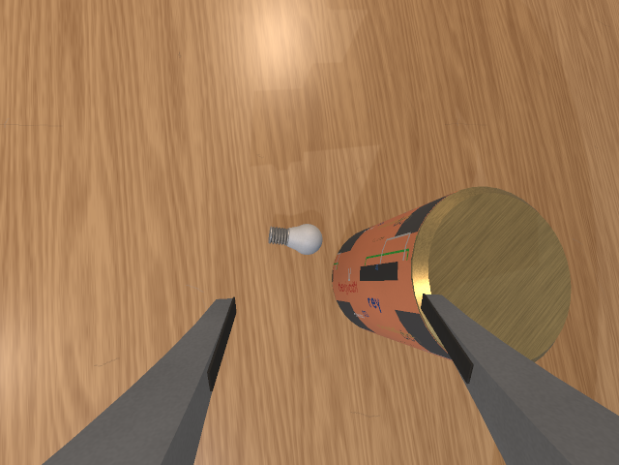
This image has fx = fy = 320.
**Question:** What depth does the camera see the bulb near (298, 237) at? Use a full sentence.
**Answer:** The bulb near (298, 237) sits 201 mm from the camera.

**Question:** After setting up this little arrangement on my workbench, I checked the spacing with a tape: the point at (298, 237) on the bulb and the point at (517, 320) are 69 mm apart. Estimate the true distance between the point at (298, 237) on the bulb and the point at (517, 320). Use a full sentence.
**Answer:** From the point at (298, 237) on the bulb to the point at (517, 320) it is 69 mm.

